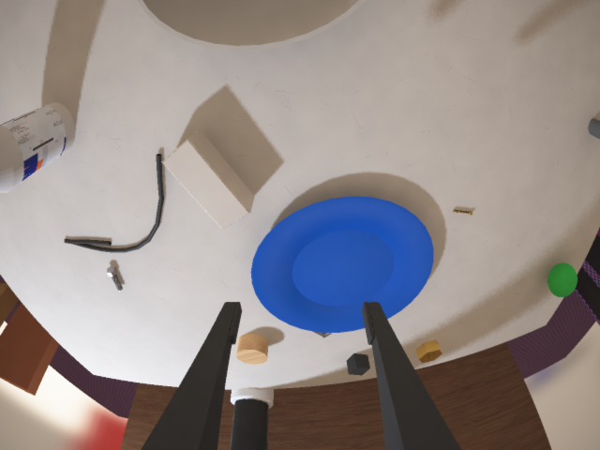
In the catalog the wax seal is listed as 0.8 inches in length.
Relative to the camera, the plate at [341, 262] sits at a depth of 11.5 inches.
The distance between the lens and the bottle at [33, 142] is 5.8 inches.
